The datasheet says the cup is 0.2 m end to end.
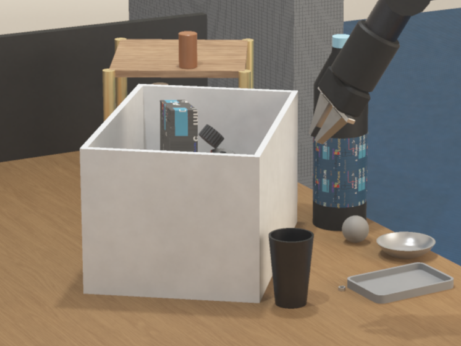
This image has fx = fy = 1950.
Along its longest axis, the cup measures 0.2 m.
